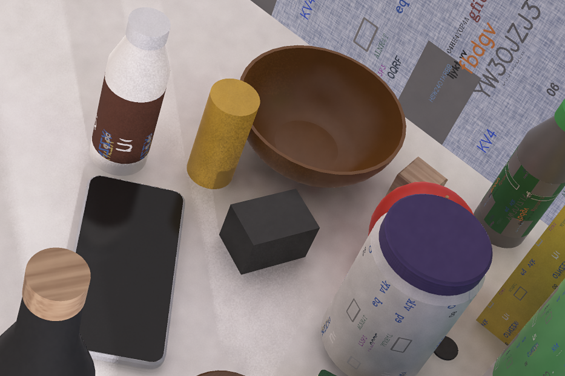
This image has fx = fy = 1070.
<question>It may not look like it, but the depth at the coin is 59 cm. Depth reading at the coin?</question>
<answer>59 cm</answer>
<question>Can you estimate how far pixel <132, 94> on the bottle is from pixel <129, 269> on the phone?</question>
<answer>9.2 cm</answer>
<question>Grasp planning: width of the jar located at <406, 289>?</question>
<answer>5.8 cm</answer>
